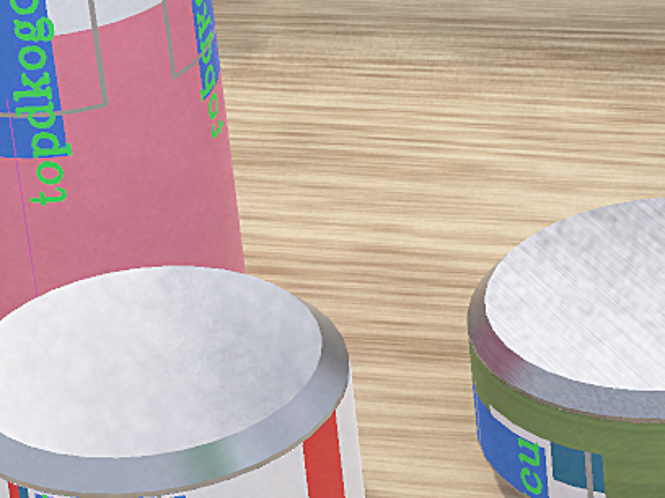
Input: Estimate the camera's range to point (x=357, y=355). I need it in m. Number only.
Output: 0.844
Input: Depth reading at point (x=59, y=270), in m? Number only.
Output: 0.79
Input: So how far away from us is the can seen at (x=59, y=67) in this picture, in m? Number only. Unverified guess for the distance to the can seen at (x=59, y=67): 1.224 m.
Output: 0.766
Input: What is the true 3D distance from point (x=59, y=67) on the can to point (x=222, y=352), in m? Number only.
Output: 0.162
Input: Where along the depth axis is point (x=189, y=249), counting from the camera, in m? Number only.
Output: 0.799
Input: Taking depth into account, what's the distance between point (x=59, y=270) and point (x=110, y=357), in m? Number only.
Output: 0.173
